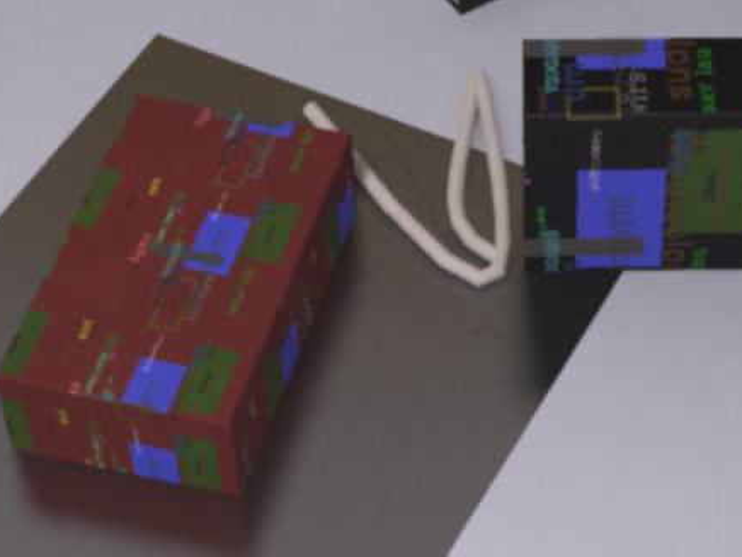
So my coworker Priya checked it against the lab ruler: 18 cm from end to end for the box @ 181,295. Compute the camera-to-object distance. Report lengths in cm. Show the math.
Actual span = 18.0 cm (as stated)
Edges: (105, 467), (247, 114)
Apparent span = sqrt((247 - 105)**2 + (467 - 114)**2) = 380 px
Focal length ~ 2460 px
Depth = focal length * actual span / apparent span = 2460 * 18.0 / 380 = 116.5 cm
